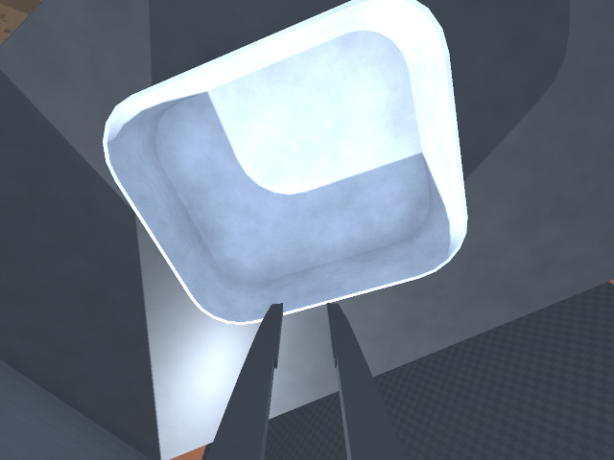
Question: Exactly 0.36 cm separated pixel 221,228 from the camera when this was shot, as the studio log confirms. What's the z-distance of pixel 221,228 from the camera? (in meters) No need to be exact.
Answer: That 0.36 cm doesn't fit this picture. I'd estimate 0.36 m.

